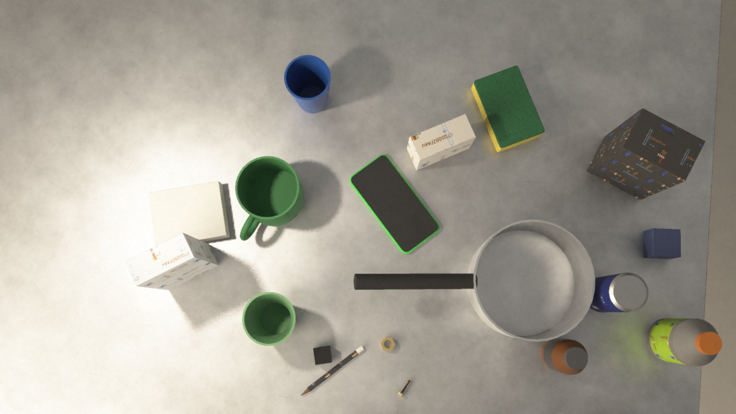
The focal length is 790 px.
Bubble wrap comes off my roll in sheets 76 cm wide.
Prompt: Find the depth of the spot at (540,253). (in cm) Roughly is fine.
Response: 119 cm

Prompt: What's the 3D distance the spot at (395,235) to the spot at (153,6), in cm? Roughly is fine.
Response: 53 cm

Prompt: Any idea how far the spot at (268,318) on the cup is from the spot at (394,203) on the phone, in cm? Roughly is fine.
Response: 26 cm

